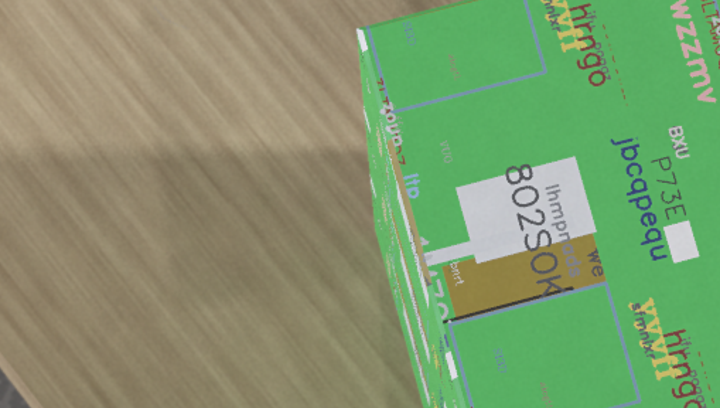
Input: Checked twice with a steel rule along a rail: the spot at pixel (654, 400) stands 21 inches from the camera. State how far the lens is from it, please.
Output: 21 inches
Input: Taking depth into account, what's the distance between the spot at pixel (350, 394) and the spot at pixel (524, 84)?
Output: ~7.4 inches
